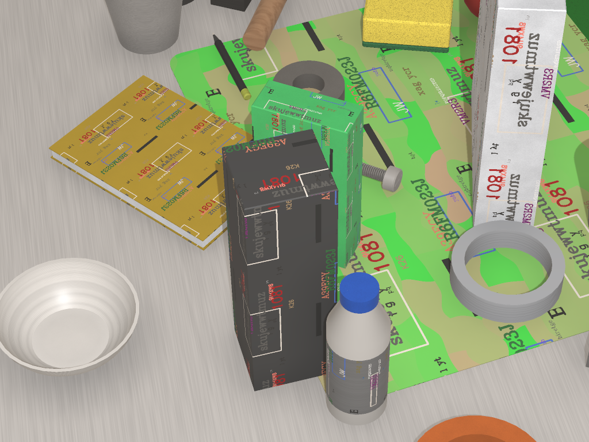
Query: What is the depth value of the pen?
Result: 1.478 meters
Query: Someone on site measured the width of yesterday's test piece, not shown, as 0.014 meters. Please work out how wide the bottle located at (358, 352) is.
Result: 0.049 meters
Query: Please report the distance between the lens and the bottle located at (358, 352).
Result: 1.117 meters
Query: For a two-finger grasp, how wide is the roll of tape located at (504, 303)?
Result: 0.097 meters
